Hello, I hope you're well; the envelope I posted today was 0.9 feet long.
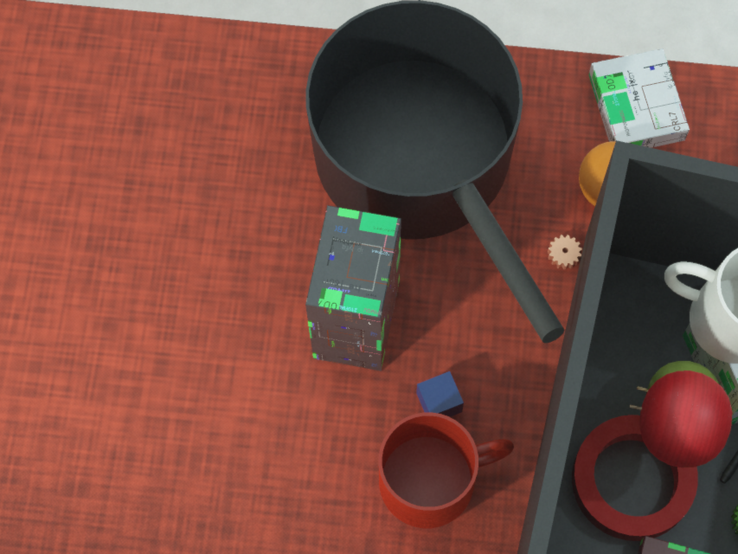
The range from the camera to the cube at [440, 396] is 4.8 feet.
